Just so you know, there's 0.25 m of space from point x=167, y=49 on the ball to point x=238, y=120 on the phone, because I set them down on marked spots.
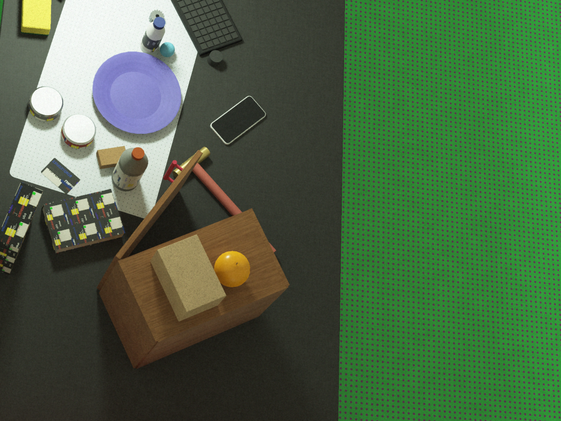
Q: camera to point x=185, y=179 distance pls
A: 3.3 m
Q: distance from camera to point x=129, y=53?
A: 3.5 m
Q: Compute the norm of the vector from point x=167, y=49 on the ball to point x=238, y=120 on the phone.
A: 0.25 m
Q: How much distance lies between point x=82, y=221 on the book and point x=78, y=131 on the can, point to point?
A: 0.23 m
